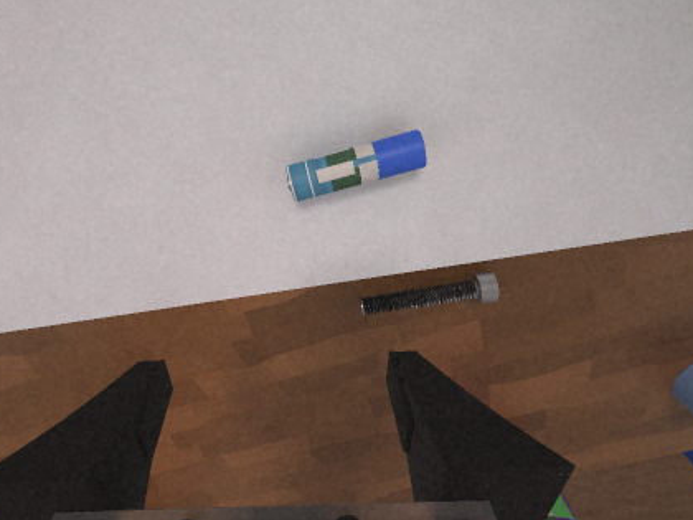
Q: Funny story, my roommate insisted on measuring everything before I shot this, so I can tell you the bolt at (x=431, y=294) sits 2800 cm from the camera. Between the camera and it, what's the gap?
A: That 2800 cm doesn't fit this picture. I'd estimate 25.7 cm.
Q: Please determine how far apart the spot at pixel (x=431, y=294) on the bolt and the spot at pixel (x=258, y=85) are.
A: about 14.9 cm
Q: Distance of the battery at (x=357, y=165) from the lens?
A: about 20.1 cm
